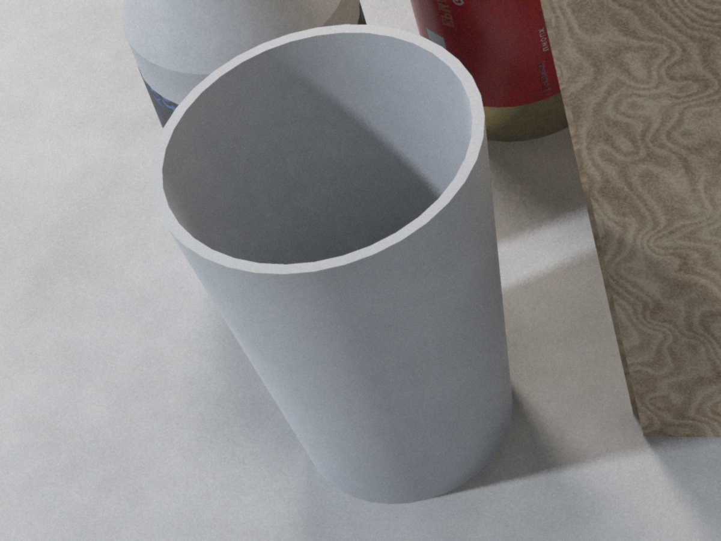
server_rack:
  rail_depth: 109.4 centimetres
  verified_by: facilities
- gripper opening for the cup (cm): 7.6
